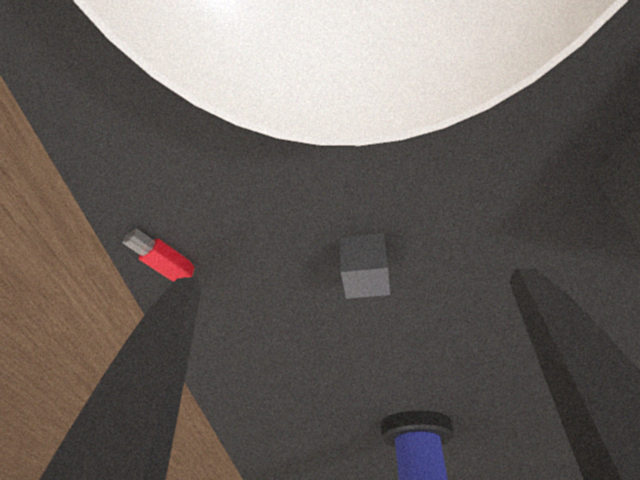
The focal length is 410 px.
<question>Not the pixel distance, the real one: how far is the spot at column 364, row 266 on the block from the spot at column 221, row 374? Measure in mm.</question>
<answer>254 mm.</answer>
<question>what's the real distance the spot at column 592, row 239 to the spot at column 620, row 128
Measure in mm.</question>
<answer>88 mm.</answer>
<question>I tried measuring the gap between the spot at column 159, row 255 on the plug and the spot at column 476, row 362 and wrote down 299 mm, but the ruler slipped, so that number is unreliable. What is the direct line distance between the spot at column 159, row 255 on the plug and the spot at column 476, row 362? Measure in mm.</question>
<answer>312 mm.</answer>
